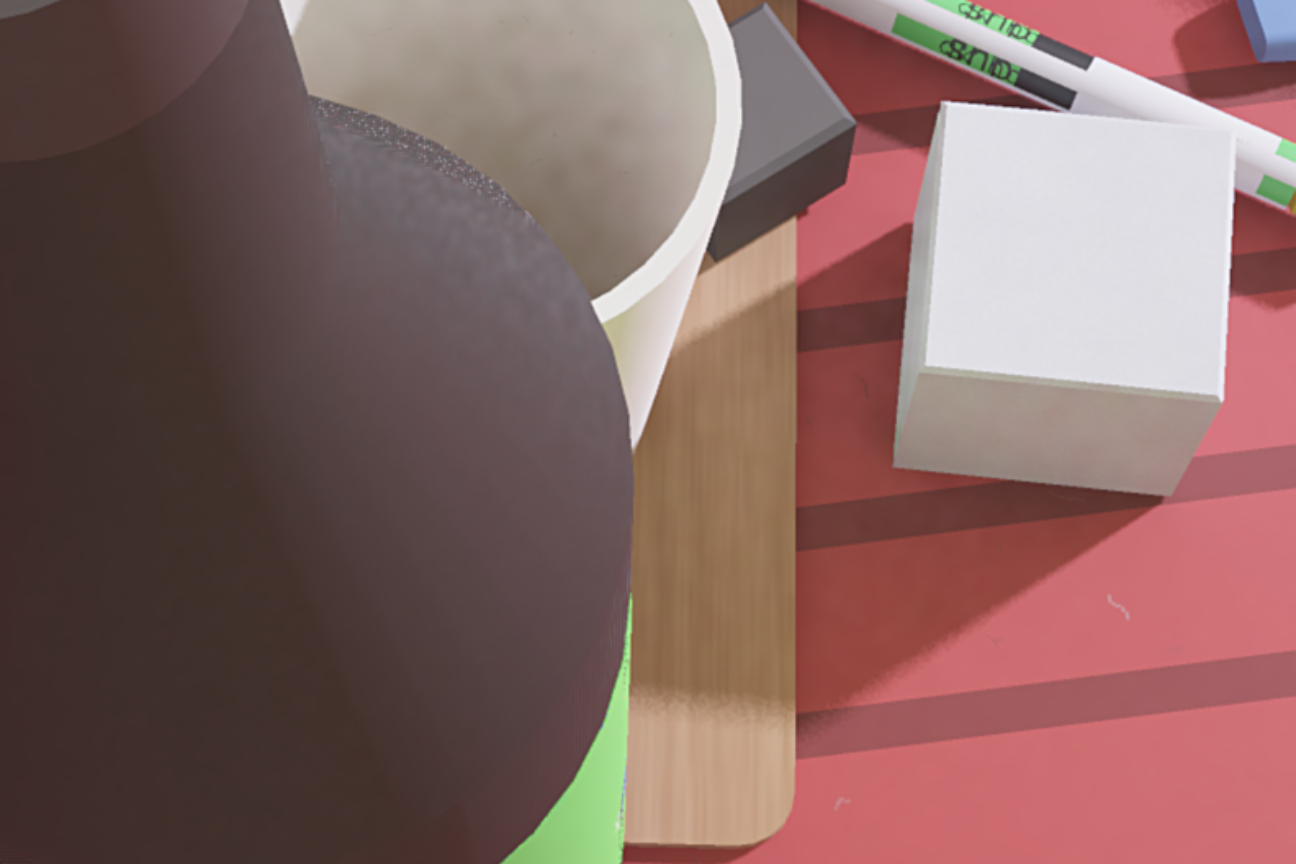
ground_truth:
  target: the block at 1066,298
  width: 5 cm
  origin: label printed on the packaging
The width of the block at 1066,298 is 5 cm.
